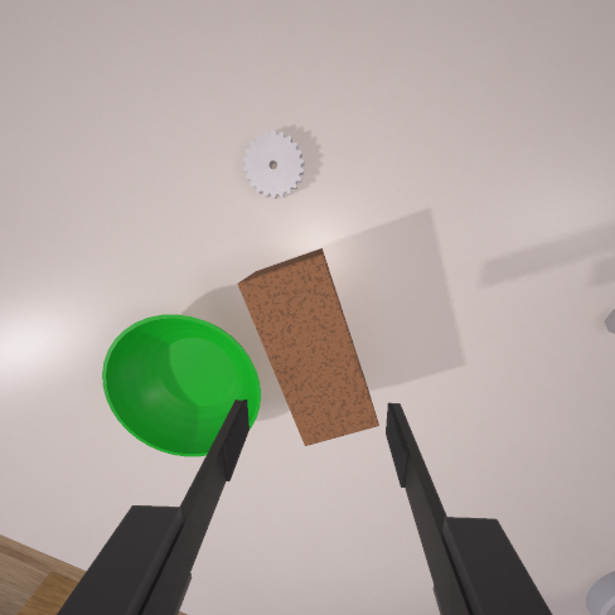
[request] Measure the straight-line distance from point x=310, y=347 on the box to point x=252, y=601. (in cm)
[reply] 35.5 centimeters
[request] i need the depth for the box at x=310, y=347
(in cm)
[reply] 20.5 centimeters
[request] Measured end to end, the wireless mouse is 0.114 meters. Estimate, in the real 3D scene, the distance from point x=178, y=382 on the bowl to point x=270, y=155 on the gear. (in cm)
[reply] 20.3 centimeters
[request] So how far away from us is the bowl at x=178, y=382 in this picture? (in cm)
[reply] 27.6 centimeters
